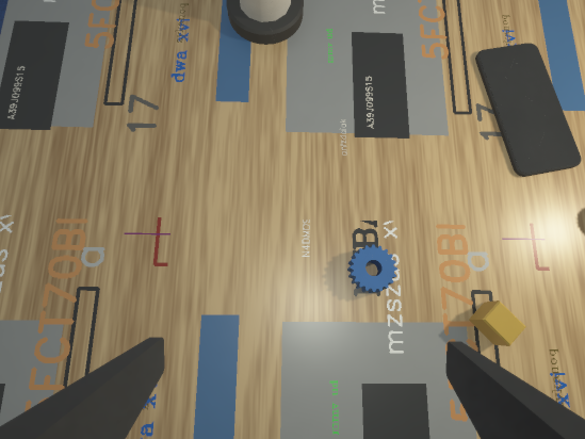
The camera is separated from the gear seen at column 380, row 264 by 16 in.
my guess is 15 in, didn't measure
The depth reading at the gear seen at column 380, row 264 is 16 in.
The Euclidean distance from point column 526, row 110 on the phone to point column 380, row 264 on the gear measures 9.9 in.
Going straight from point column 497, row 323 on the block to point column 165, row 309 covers 12.4 in.
